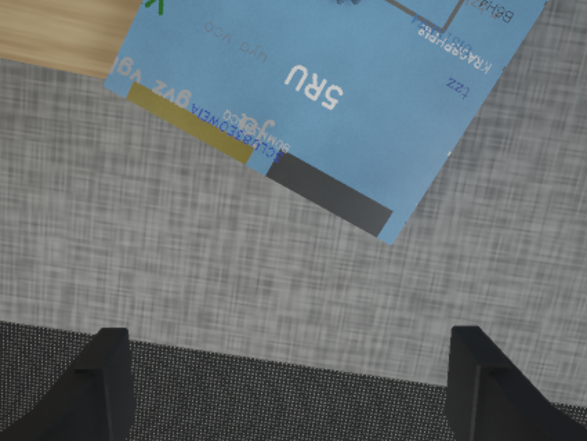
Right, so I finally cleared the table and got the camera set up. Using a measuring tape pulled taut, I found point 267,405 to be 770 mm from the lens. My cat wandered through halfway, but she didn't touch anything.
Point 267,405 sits 770 mm from the camera.
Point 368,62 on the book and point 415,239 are 64 mm apart.
